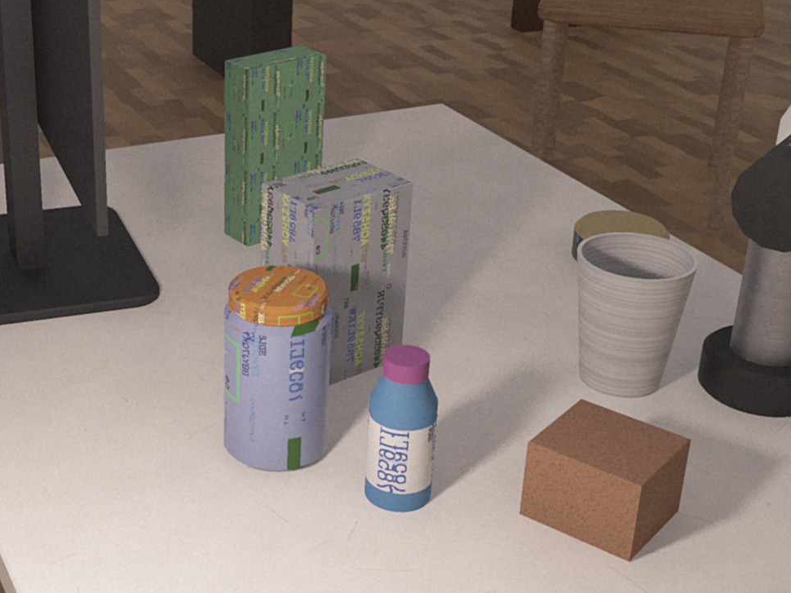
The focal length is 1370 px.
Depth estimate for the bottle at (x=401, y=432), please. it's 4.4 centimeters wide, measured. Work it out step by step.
Physical size ~ 4.4 cm (as stated)
Opposite edges: (367, 426), (435, 430)
Apparent size = sqrt((435 - 367)**2 + (430 - 426)**2) = 68 px
Distance = focal length * physical size / apparent size = 1370 * 4.4 / 68 = 88.6 cm
